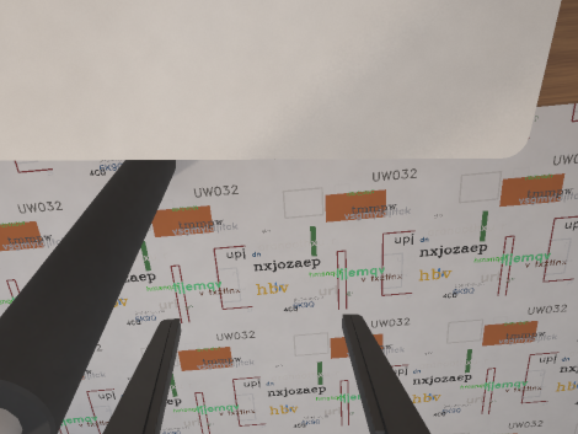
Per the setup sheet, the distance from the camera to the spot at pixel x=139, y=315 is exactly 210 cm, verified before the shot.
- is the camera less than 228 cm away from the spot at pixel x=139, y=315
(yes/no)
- Yes
